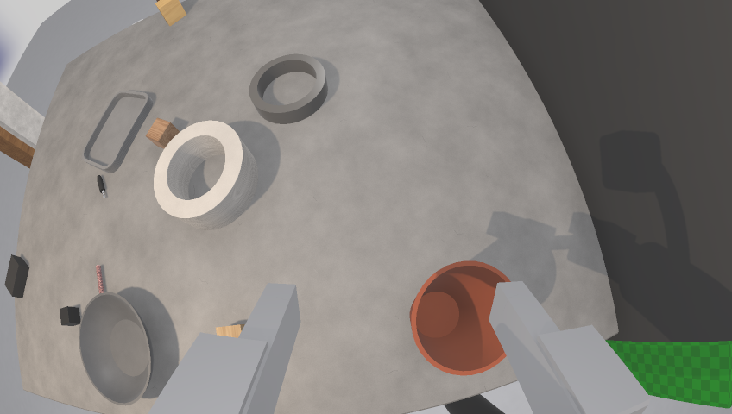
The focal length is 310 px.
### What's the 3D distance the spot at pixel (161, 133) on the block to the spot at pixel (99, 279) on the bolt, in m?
~0.212 m

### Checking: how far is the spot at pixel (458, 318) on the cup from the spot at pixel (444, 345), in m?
My estimate is 0.046 m.

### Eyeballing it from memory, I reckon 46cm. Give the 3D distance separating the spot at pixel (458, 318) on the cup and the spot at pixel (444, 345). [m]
Just about 0.046 m.

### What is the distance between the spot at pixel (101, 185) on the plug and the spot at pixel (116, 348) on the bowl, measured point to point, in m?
Around 0.232 m.

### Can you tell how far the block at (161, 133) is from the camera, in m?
Roughly 0.332 m from the viewpoint.

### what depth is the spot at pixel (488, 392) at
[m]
Depth: 1.016 m.

